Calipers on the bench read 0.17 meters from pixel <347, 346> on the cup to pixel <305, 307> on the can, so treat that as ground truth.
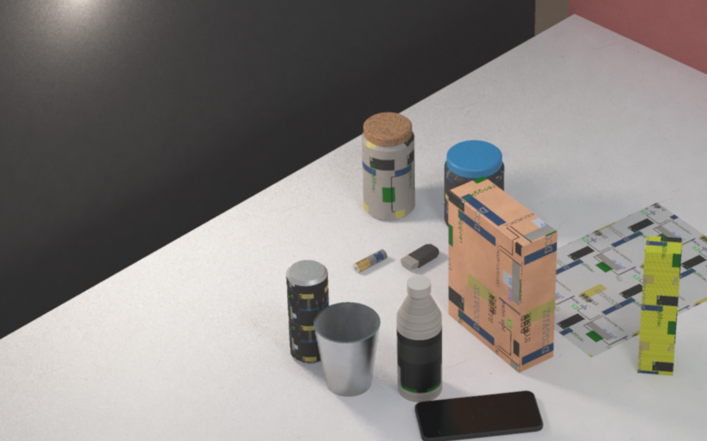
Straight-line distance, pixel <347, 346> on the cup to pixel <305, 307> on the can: 0.17 meters.
